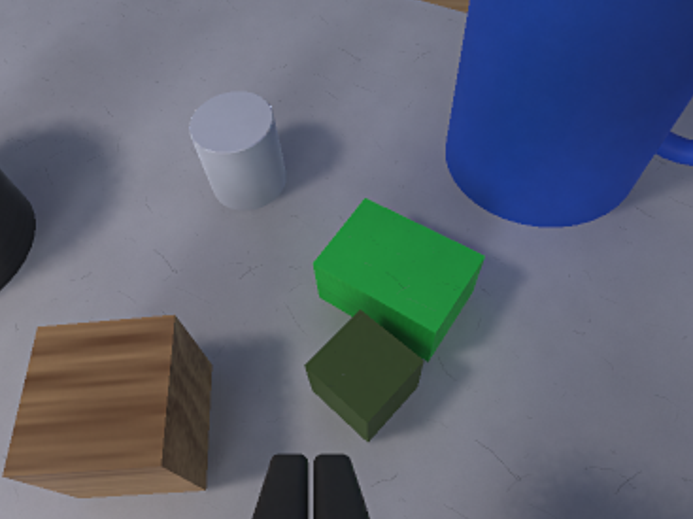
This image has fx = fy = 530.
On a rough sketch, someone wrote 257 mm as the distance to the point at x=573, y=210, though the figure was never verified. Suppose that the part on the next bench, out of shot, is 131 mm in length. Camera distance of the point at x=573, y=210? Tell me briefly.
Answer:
Depth: 230 mm.
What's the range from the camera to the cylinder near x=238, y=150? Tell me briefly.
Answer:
The cylinder near x=238, y=150 sits about 218 mm away.
